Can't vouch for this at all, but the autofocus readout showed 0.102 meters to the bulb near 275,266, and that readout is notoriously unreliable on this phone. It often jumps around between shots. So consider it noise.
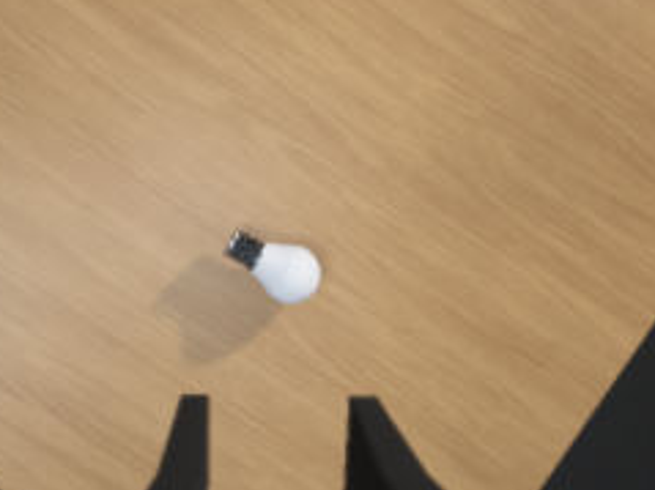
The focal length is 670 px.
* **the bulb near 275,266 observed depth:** 0.338 meters
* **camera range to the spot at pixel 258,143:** 0.358 meters
